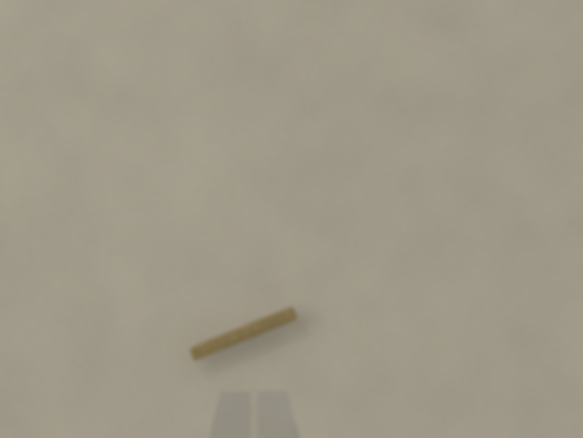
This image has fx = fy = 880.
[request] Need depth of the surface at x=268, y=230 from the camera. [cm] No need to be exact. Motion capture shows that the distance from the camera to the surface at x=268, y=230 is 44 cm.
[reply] 44
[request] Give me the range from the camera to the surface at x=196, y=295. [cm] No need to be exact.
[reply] 44
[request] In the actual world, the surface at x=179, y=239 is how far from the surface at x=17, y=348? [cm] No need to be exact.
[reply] 10
